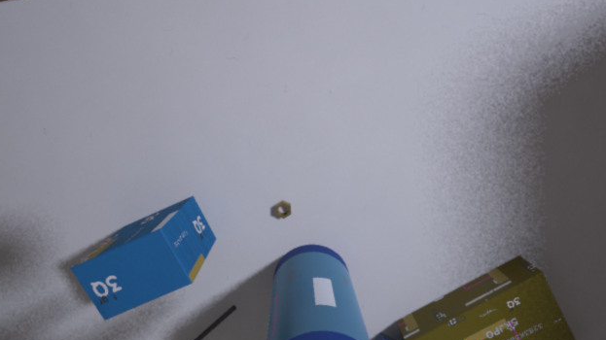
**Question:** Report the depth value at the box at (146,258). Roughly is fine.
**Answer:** Looks like 0.22 m.

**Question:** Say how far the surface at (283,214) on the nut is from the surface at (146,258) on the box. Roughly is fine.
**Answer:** About 0.11 m apart.

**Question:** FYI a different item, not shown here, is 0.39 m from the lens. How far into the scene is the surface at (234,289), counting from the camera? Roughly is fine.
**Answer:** Somewhere near 0.31 m.

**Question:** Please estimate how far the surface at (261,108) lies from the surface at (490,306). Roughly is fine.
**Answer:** Close to 0.25 m.

